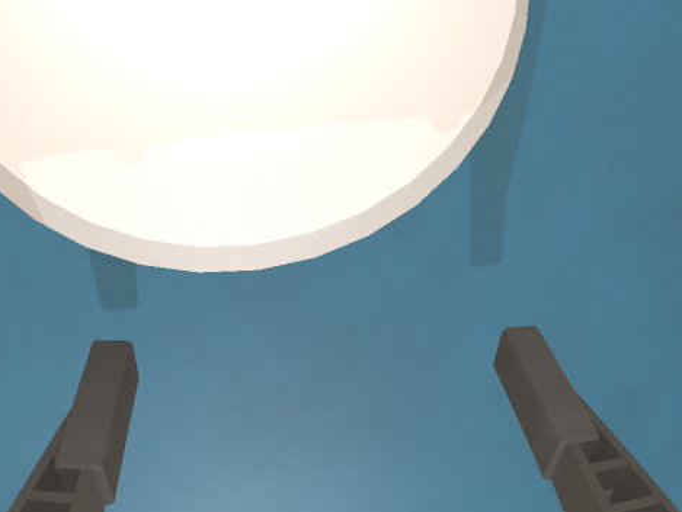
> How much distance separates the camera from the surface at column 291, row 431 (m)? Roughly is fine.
0.11
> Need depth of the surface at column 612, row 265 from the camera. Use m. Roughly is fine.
0.12
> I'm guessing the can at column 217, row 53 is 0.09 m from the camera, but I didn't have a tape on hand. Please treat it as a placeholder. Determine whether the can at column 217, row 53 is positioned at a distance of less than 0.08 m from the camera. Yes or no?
Yes.
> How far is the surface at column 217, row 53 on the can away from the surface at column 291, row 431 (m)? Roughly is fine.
0.08
